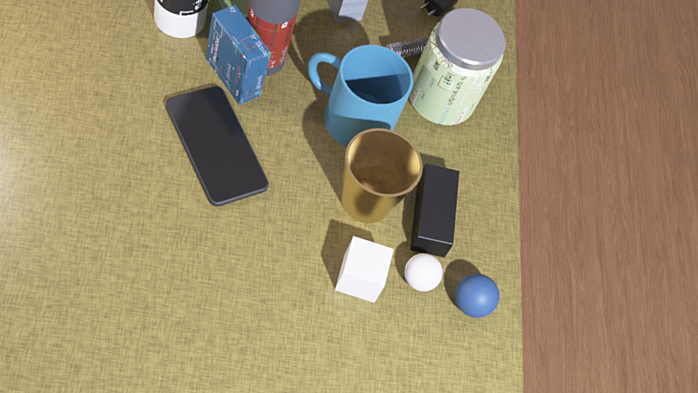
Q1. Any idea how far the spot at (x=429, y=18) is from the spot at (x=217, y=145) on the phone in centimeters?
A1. 34 cm

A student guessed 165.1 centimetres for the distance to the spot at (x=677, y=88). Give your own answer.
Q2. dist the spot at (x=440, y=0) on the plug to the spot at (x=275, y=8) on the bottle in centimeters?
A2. 26.5 cm

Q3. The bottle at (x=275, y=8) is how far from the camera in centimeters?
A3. 104.9 cm

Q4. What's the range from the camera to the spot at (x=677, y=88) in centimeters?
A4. 231.7 cm

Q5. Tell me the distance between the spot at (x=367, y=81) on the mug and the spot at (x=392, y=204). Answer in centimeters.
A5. 17.8 cm

